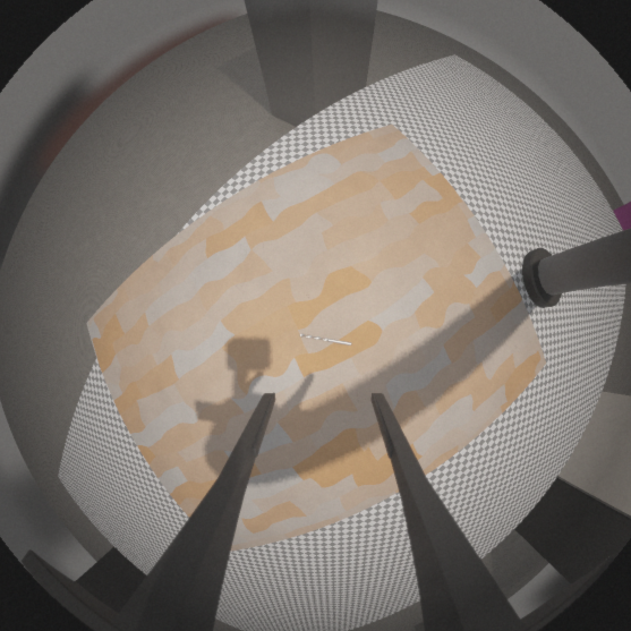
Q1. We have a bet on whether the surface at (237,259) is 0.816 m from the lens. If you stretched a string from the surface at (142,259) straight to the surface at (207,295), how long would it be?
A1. About 1.305 m.

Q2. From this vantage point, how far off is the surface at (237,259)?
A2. About 0.267 m.

